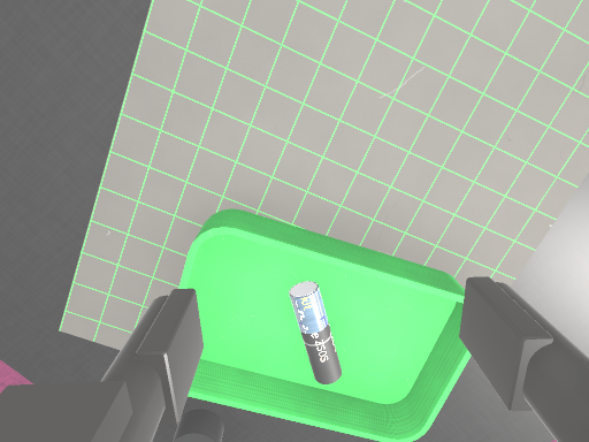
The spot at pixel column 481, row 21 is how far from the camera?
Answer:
7.5 inches.
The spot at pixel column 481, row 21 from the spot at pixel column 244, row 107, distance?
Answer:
5.1 inches.
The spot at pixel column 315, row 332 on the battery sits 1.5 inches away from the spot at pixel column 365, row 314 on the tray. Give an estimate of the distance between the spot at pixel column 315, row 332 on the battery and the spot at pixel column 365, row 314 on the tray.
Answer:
1.5 inches.
